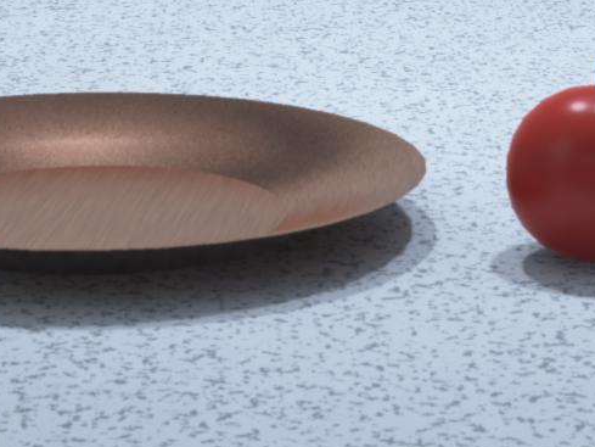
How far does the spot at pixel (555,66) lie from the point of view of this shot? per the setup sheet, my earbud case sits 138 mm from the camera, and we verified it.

1341 mm

